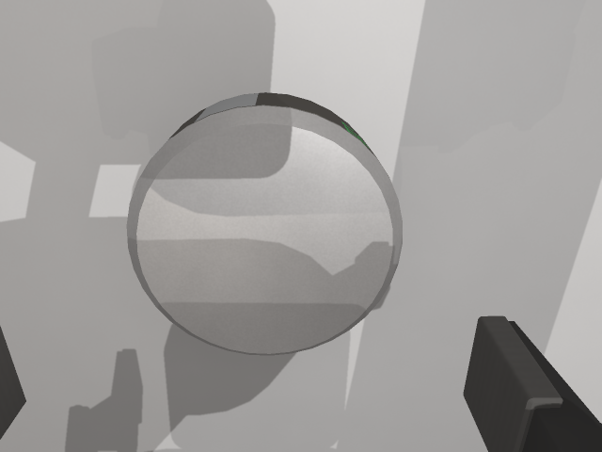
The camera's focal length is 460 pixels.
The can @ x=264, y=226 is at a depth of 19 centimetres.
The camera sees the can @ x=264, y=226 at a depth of 19 centimetres.
